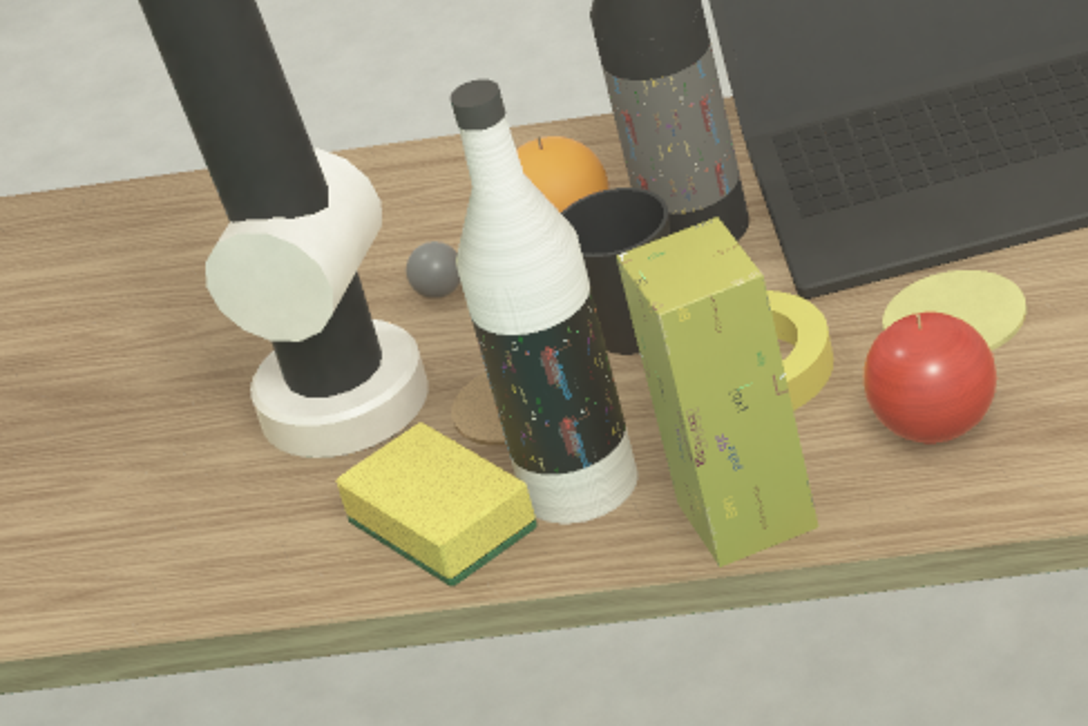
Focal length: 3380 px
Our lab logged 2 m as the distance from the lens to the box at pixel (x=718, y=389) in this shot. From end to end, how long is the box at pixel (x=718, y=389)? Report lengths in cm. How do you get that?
Depth ≈ 200.0 cm (given)
Edge pixels: (681, 233), (760, 549)
Span in pixels = sqrt((760 - 681)^2 + (549 - 233)^2) = 326 px
Real span = depth * span in pixels / focal length = 200.0 * 326 / 3380 = 19.3 cm
